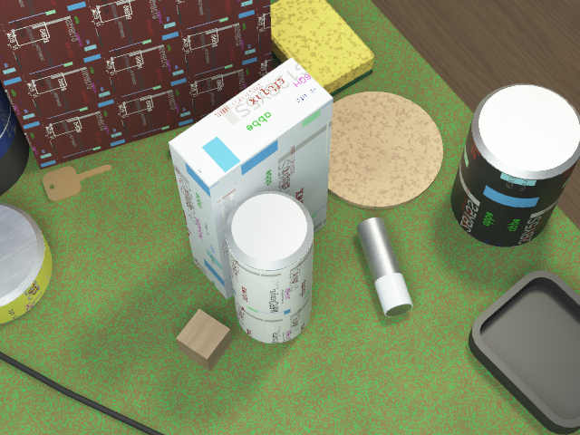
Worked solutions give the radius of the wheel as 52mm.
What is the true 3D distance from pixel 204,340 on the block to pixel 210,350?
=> 8mm
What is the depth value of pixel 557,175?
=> 653mm
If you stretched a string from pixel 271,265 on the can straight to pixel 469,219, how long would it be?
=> 195mm
